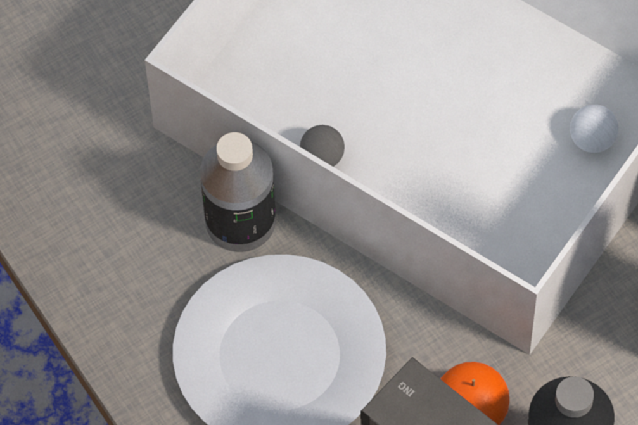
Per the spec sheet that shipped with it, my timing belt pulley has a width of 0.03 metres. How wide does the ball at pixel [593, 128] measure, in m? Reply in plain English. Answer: Width-wise, the ball at pixel [593, 128] comes in at 0.04 metres.
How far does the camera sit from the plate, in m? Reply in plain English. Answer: Relative to the camera, the plate sits at a depth of 2.5 metres.
